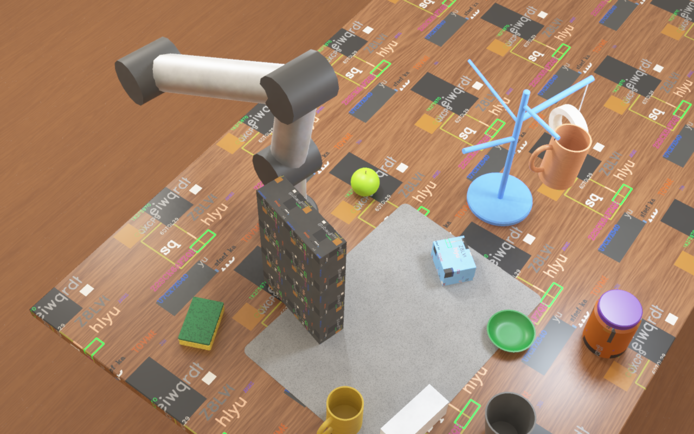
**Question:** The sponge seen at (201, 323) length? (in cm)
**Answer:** 10 centimetres.

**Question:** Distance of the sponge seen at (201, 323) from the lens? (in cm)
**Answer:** Roughly 178 centimetres.

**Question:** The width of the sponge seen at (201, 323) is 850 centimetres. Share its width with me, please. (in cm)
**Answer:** Roughly 7 centimetres. The 850 centimetres figure must have the wrong number or unit.

